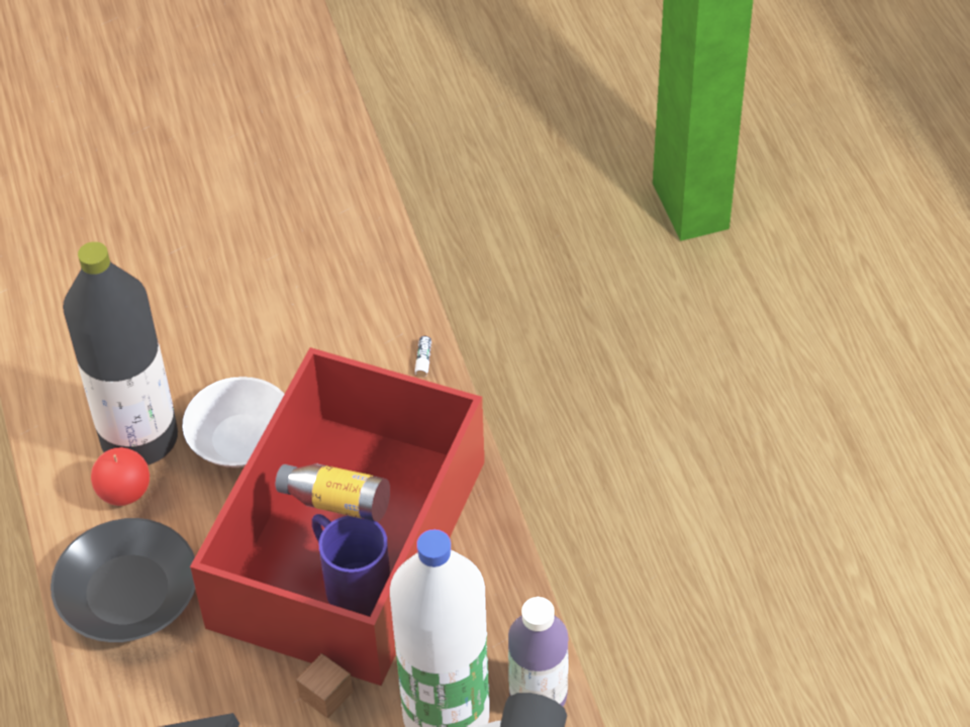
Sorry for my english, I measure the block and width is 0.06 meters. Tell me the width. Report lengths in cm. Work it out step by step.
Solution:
Physical size ~ 6.0 cm (given)
No estimate is needed, so the answer is 6.0 cm.
